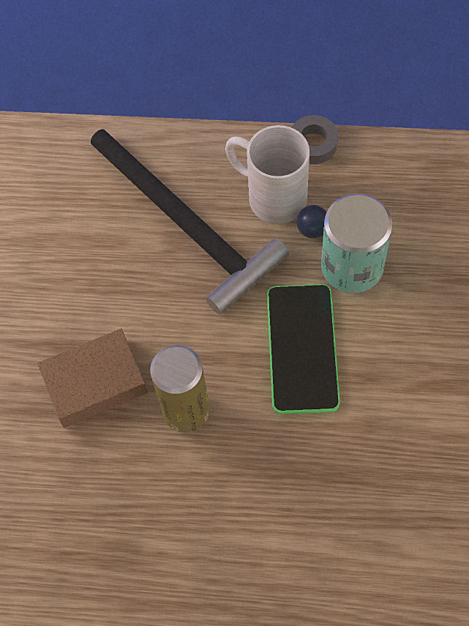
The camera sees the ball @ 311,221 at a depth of 1255 millimeters.
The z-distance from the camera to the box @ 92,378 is 1191 millimeters.
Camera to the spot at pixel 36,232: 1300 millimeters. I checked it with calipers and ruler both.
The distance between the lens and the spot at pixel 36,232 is 1300 millimeters.
